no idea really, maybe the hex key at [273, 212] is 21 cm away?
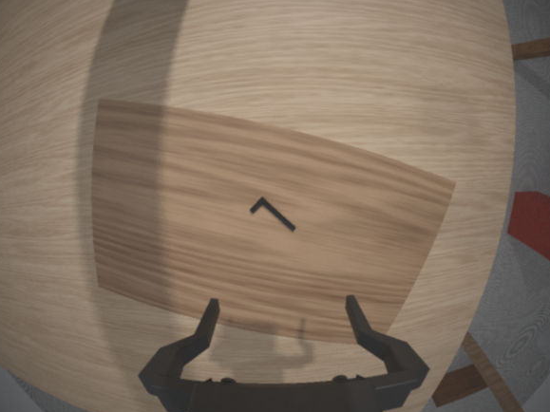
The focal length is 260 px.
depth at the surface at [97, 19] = 17.9 cm
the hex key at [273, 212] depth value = 23.6 cm
